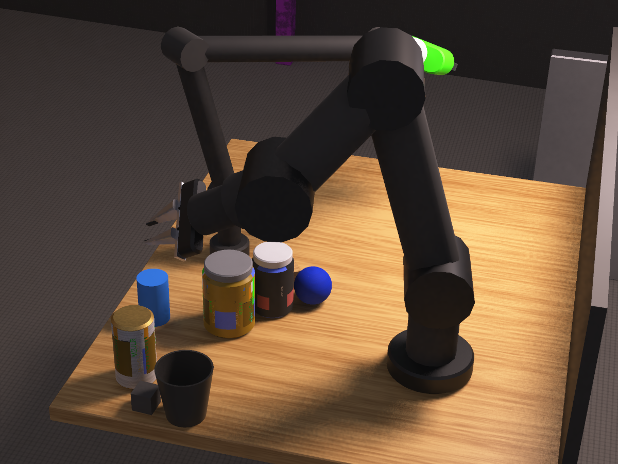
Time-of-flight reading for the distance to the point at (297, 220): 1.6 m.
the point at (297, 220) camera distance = 1.6 m
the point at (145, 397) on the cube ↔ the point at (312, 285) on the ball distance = 0.4 m
